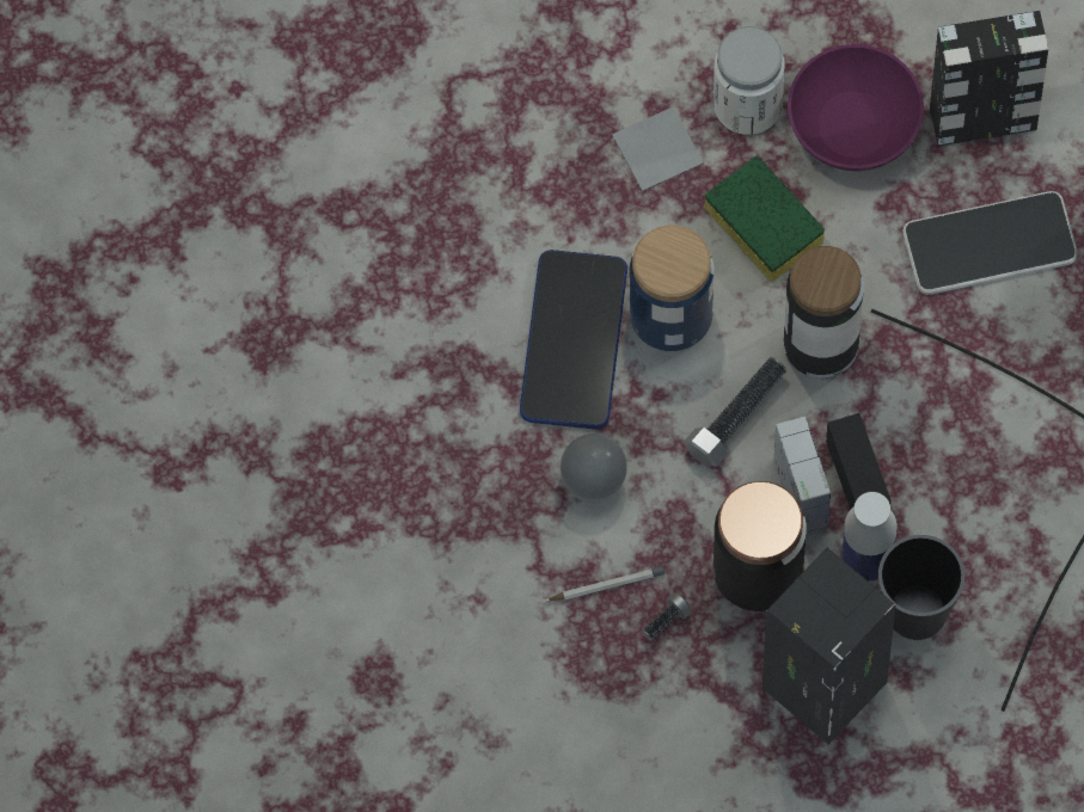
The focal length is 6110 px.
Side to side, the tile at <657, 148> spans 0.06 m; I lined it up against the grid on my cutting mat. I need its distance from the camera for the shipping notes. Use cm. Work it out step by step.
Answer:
Actual size ≈ 6.0 cm (given)
Endpoints: (627, 162), (688, 135)
Size in pixels = √((688 − 627)² + (162 − 135)²) = 67 px
Depth = focal length × actual size ÷ size in pixels = 6110 × 6.0 ÷ 67 = 547.2 cm
